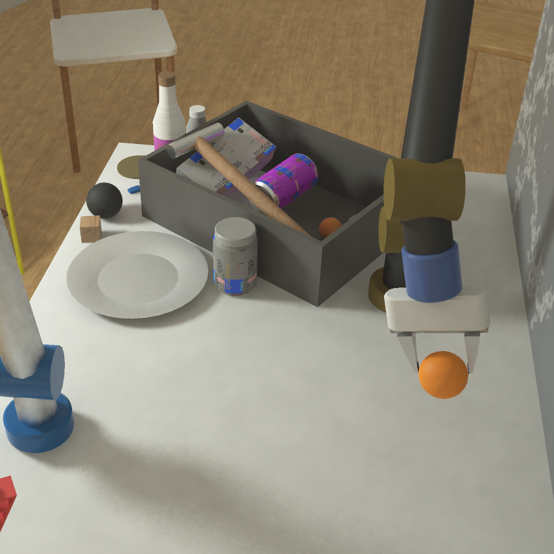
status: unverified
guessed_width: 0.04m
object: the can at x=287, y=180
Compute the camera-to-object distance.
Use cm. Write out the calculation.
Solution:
Real span ~ 6.4 cm
Opposite edges: (278, 165), (299, 195)
Apparent span = sqrt((299 - 278)**2 + (195 - 165)**2) = 37 px
Focal length ~ 840 px
Depth = focal length * real span / apparent span = 840 * 6.4 / 37 = 145.3 cm
